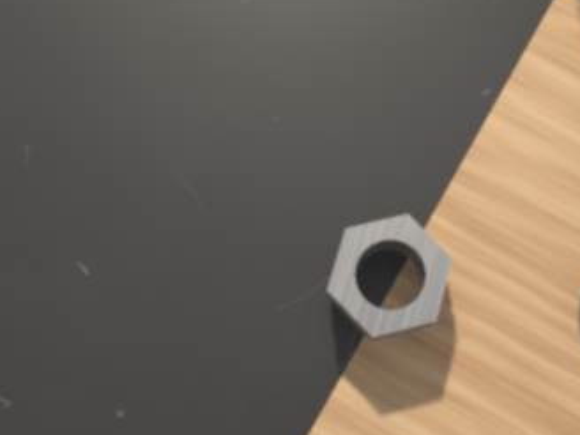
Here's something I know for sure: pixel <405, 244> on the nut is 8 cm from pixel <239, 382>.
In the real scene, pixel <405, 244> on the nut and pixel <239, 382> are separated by 8 cm, point to point.
